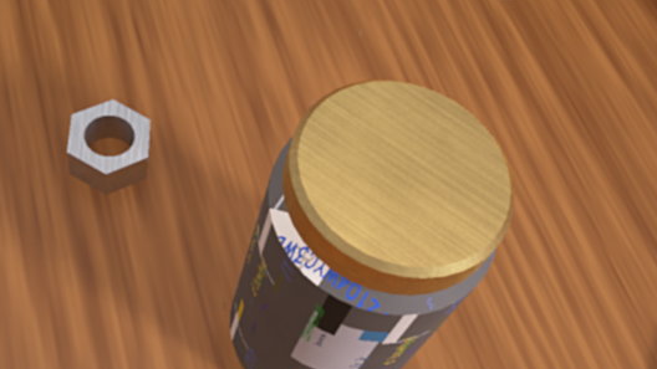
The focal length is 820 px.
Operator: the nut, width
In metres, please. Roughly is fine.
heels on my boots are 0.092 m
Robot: Something like 0.03 m.
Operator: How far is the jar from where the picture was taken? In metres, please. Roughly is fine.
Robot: The camera is 0.21 m from the jar.
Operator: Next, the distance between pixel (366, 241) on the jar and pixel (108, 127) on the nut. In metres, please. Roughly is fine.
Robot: ~0.17 m
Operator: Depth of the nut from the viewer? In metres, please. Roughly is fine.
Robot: Estimated at 0.35 m.
